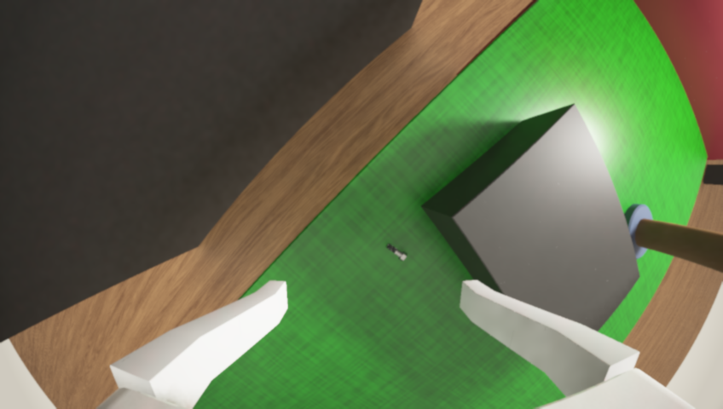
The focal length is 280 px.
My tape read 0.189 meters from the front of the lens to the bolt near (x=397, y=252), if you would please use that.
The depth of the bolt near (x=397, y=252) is 0.189 meters.
